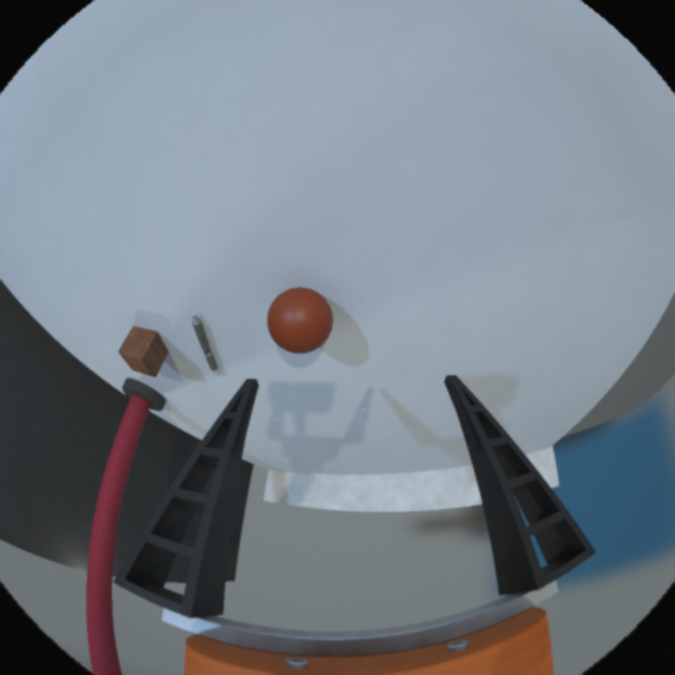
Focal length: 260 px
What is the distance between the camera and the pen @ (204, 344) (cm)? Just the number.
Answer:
22.1
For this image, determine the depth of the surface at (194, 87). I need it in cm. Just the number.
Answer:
6.9
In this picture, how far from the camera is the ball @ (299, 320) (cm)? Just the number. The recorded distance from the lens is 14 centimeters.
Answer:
14
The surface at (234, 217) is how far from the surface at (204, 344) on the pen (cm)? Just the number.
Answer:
13.2
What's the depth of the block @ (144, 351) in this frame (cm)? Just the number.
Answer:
20.3
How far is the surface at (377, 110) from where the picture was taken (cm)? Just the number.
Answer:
8.1
